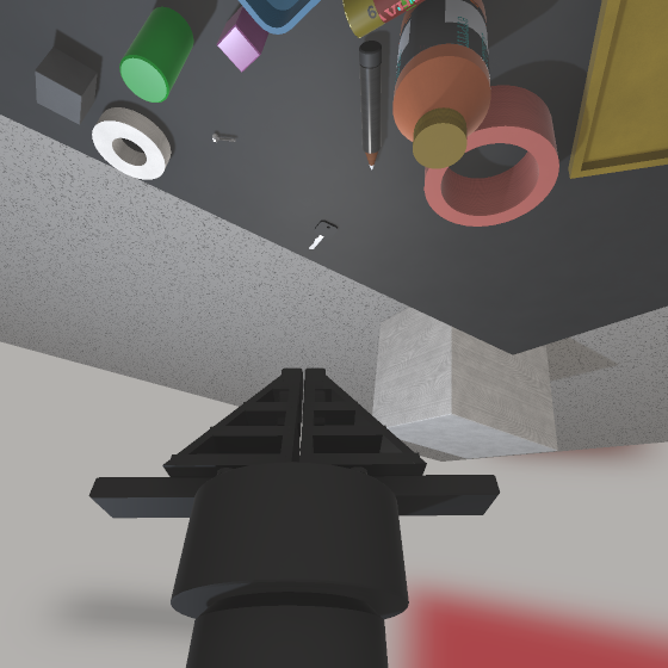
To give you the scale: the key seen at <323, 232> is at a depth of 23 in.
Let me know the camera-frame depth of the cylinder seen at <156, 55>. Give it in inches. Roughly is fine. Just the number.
13
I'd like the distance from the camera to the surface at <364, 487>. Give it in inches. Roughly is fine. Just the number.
5
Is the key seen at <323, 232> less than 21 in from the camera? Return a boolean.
false
